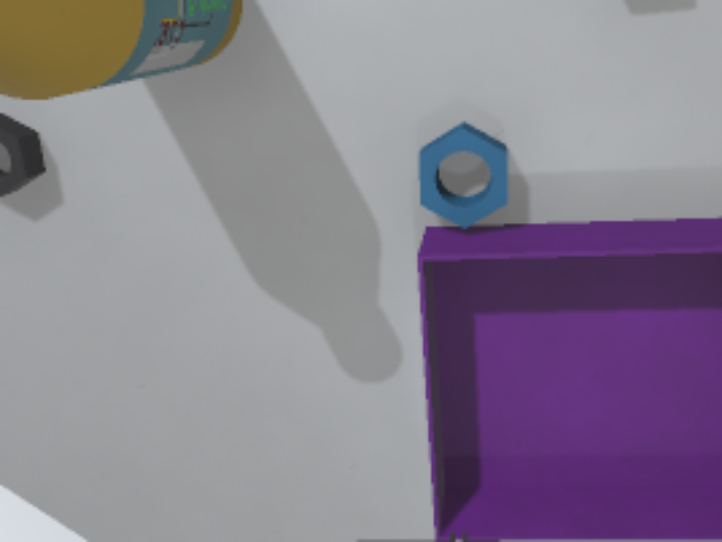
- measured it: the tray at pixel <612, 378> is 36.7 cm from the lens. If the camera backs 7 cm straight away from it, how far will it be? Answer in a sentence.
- That comes to 43.7 cm.
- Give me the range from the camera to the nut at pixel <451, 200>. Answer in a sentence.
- That's 34.1 cm.
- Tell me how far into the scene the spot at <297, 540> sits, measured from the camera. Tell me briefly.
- 42.9 cm from the camera.
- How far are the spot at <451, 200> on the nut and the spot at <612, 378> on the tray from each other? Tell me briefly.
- Straight line: 11.7 cm.
